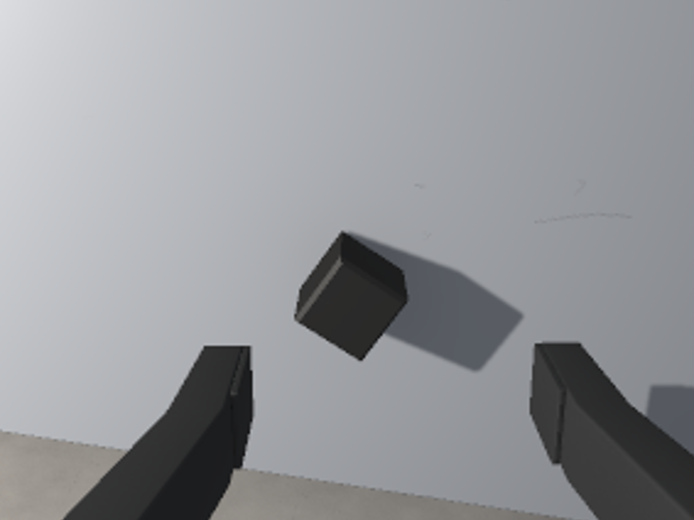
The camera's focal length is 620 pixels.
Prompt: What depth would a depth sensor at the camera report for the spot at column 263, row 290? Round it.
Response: Approximately 23 centimeters.

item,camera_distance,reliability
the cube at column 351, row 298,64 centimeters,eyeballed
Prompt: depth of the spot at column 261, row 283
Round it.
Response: Approximately 23 centimeters.

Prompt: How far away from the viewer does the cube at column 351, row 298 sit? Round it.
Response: Approximately 20 centimeters.

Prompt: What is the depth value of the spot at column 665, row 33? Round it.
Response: Approximately 19 centimeters.

